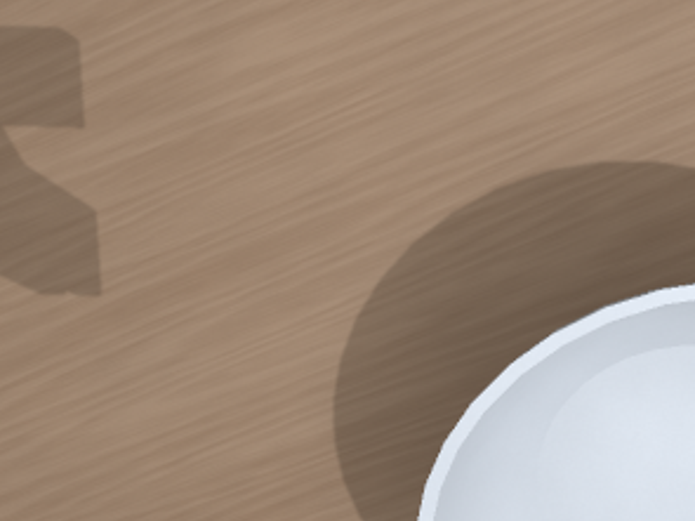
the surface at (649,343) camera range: 8.8 inches.
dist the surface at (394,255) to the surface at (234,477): 2.6 inches.
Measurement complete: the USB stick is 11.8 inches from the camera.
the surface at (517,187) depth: 8.6 inches.
